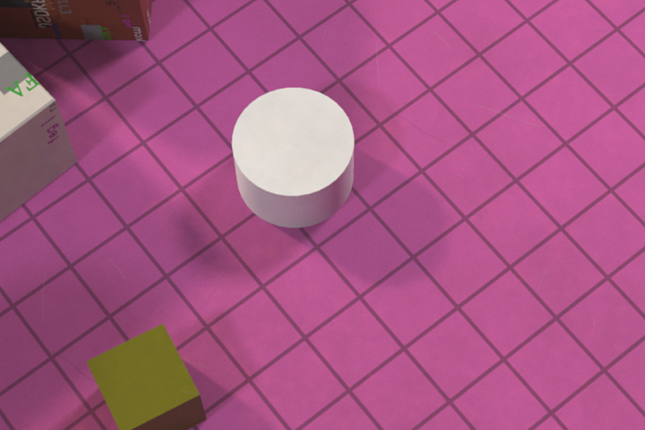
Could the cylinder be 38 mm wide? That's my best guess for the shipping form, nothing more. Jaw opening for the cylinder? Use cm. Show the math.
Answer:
Distance from the camera ~ 55.4 cm
Endpoints: (234, 157), (353, 157)
Apparent size = 353 - 234 = 119 px
Focal length ~ 1470 px
Physical size = distance from the camera * apparent size / focal length = 55.4 * 119 / 1470 = 4.5 cm
